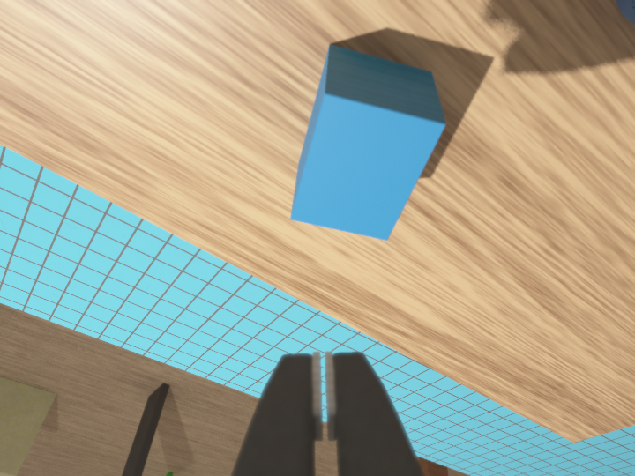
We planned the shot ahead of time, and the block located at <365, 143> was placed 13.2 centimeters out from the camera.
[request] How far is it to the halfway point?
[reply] That comes to 6.6 centimeters.
